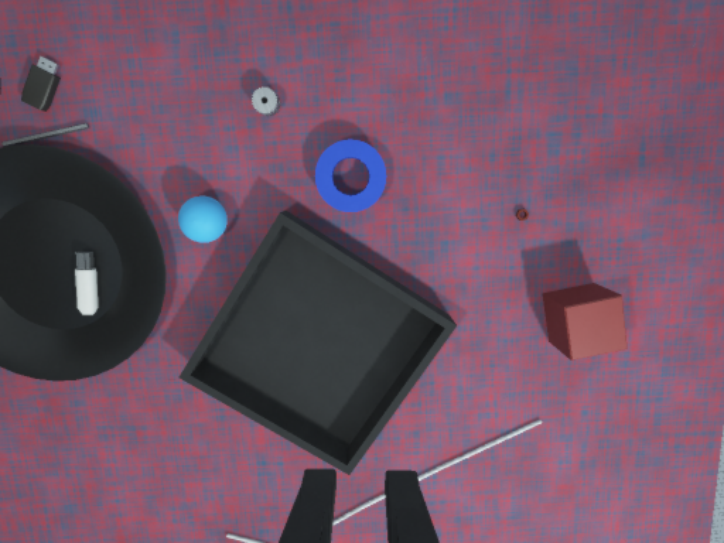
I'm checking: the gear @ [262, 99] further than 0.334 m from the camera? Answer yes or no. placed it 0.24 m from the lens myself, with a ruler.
No.

